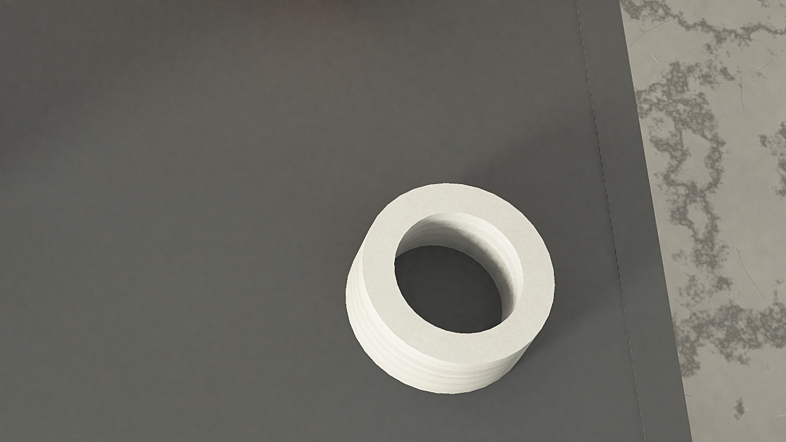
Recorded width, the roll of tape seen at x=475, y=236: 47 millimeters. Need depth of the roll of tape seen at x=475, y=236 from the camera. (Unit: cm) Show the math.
Physical size = 4.7 cm, as given
Edge pixels: (364, 239), (534, 338)
Size in the image = √((534 − 364)² + (338 − 239)²) = 197 px
Focal length ≈ 2140 px
Depth = focal length × physical size ÷ size in the image = 2140 × 4.7 ÷ 197 = 51.1 cm
